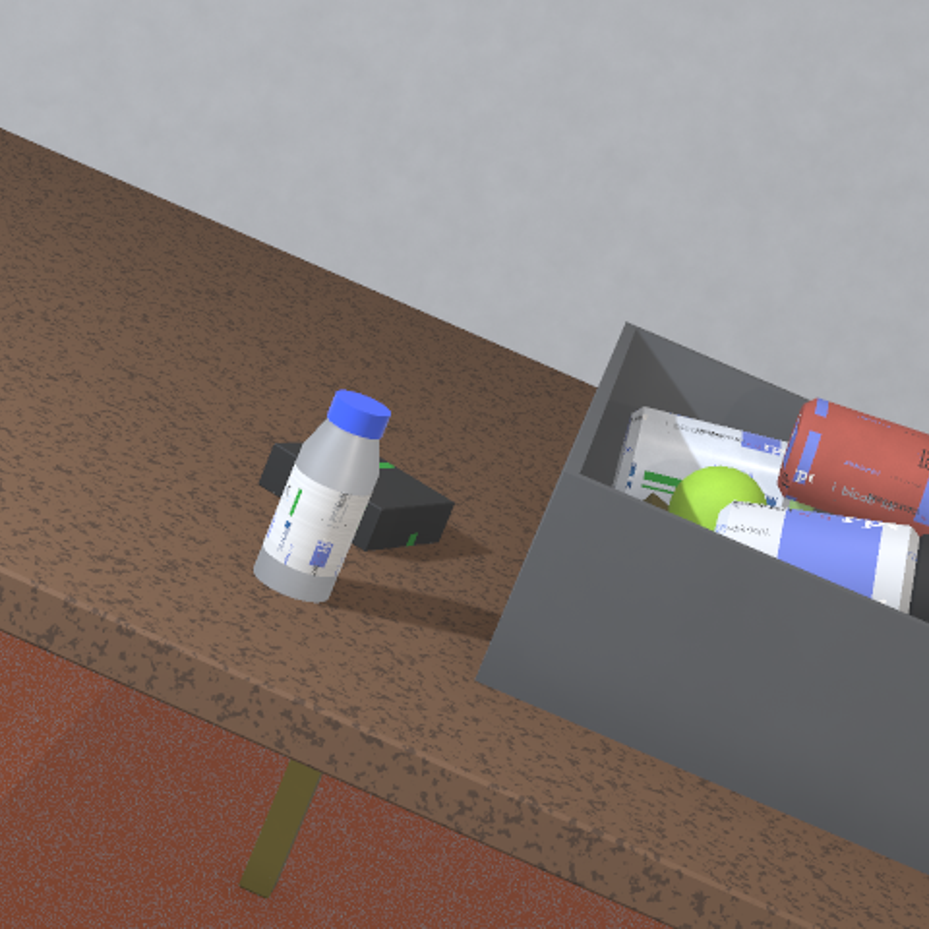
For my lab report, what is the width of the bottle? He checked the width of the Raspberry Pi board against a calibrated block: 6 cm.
4 cm
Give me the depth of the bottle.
137 cm
